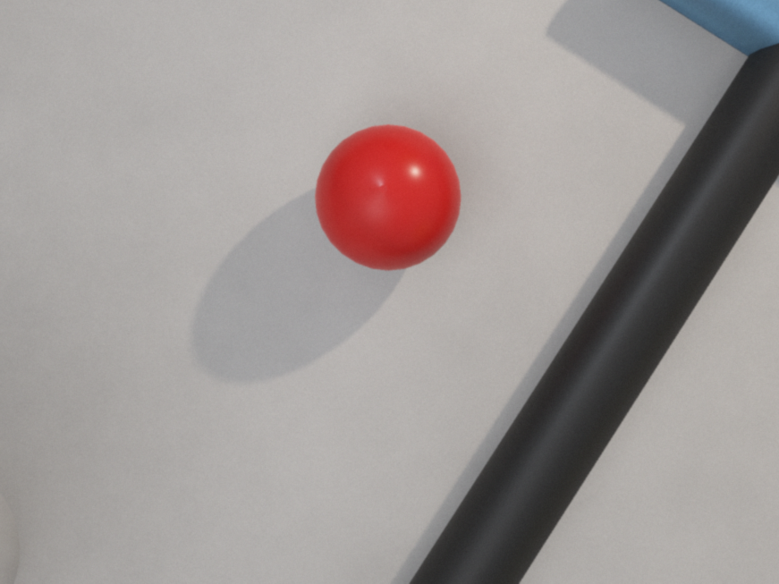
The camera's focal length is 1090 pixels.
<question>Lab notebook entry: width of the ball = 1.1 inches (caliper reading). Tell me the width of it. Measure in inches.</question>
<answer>1.1</answer>
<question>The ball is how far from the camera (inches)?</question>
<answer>8</answer>
